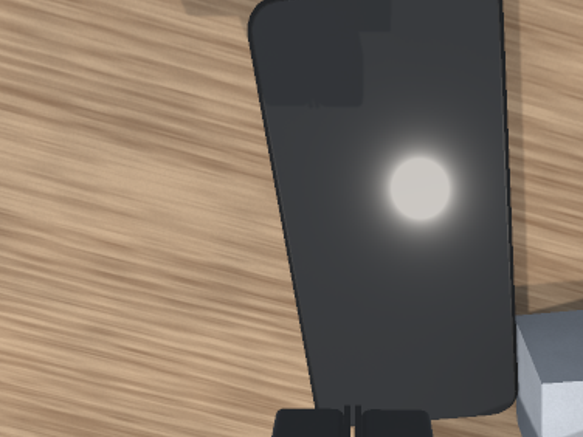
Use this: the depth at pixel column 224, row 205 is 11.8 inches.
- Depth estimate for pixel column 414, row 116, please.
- 10.4 inches.
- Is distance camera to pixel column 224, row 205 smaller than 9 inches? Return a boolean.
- False
